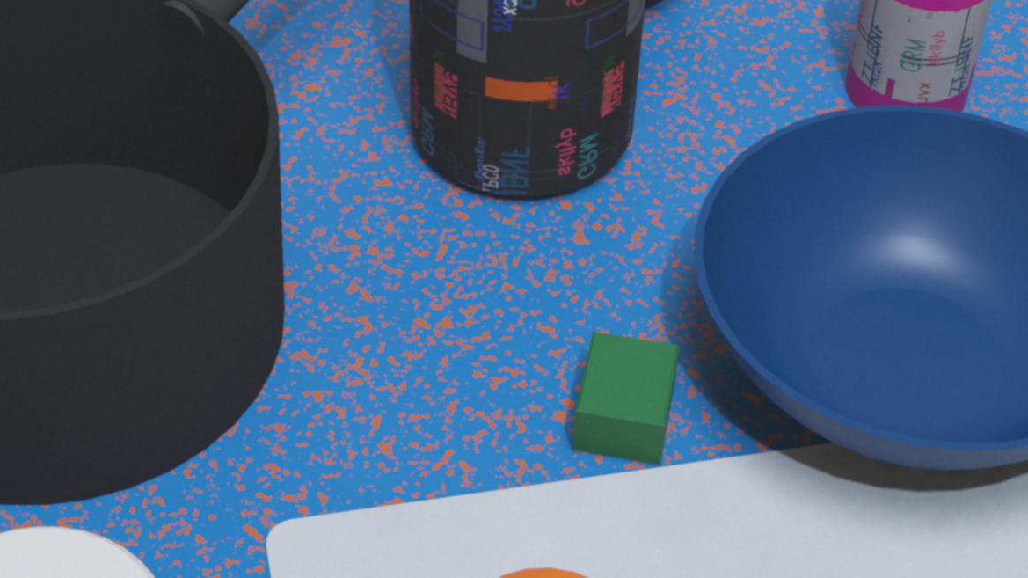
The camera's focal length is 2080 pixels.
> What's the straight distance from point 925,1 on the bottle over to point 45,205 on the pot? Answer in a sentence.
From point 925,1 on the bottle to point 45,205 on the pot it is 34 cm.
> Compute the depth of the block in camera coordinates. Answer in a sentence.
Relative to the camera, the block sits at a depth of 69.7 cm.
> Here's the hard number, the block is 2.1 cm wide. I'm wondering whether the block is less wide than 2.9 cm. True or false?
true
